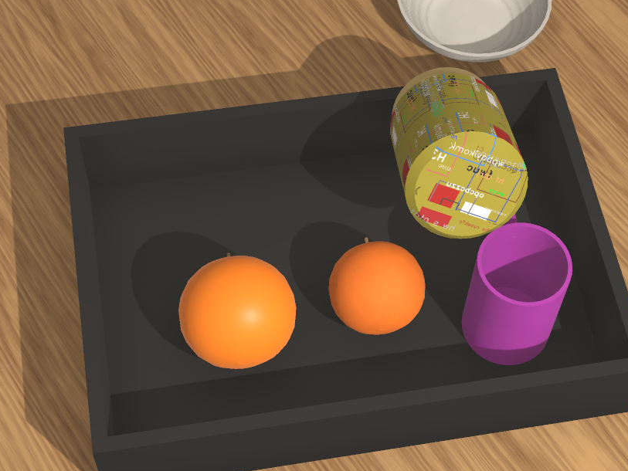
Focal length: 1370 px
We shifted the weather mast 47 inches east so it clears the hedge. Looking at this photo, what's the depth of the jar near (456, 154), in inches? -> 36.1
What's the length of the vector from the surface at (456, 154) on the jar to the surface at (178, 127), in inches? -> 8.9
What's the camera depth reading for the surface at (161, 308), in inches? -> 40.4
